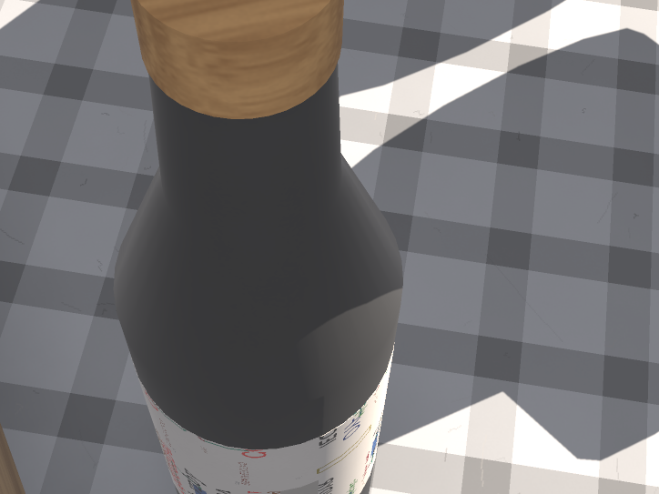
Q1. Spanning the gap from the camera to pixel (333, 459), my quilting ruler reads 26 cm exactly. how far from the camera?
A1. 26 cm.

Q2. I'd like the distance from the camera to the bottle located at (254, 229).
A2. 18.6 cm.

